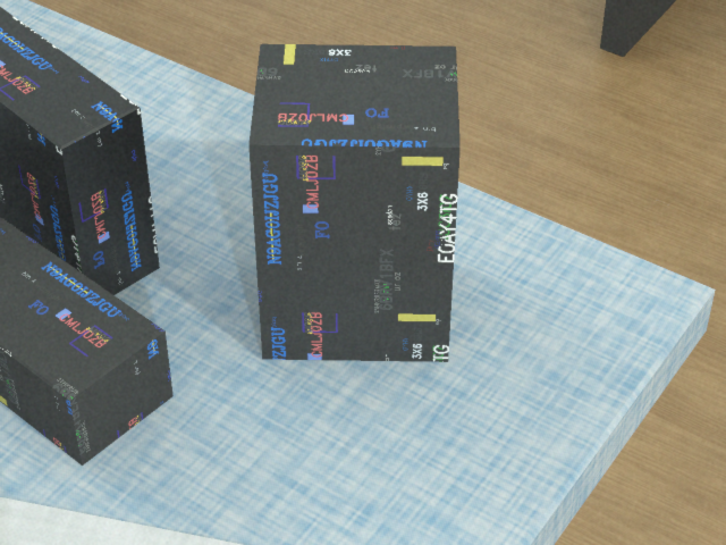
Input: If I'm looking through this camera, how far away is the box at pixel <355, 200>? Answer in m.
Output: 0.574 meters
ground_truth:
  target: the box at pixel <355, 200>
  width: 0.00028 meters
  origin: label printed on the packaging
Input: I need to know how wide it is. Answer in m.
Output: 0.00028 meters can't be right. It looks like about 0.075 meters.
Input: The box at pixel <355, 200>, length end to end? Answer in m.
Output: 0.126 meters
